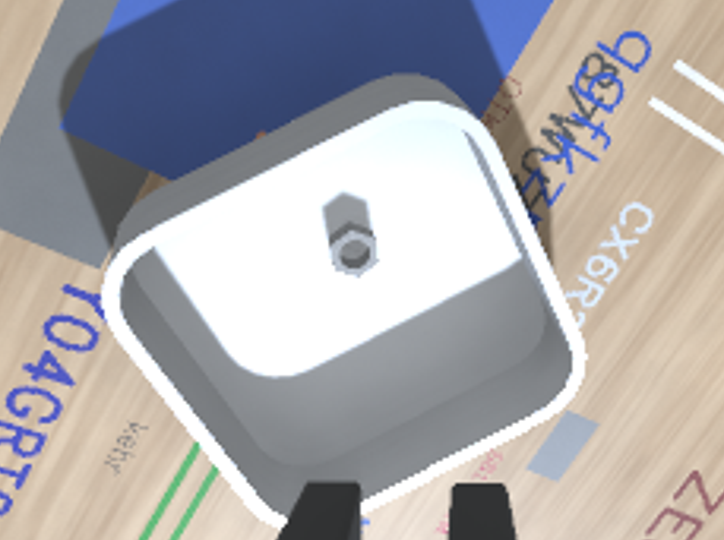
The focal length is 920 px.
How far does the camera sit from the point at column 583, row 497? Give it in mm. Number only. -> 400
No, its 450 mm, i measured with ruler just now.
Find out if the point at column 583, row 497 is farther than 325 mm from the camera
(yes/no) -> yes
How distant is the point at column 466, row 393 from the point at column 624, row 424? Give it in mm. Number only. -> 88
